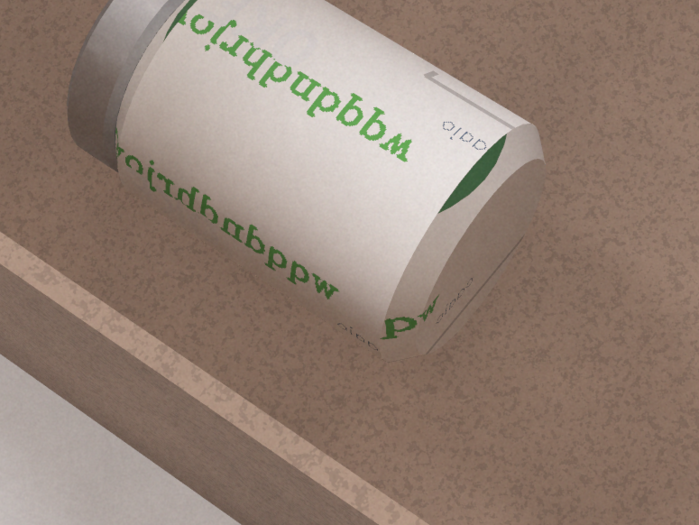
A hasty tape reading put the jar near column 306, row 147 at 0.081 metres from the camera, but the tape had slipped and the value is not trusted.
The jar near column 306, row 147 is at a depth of 0.431 metres.
